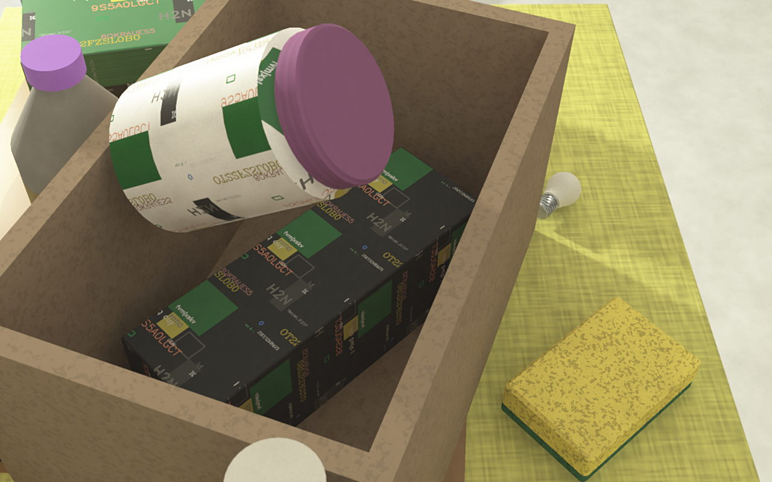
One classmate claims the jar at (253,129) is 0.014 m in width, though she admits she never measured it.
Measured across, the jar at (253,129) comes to 0.075 m.
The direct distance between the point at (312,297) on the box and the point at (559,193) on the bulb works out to 0.22 m.
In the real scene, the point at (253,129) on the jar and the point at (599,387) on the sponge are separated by 0.261 m, point to point.
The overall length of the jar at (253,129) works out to 0.133 m.
